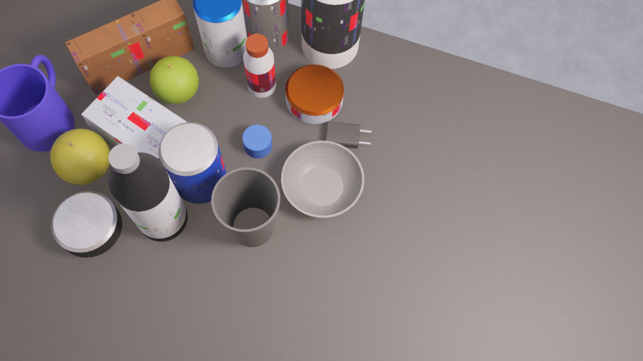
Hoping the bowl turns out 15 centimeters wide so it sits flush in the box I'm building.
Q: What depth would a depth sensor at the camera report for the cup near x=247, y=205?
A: Roughly 86.6 centimeters from the viewpoint.
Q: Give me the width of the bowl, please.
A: Somewhere near 11.3 centimeters.
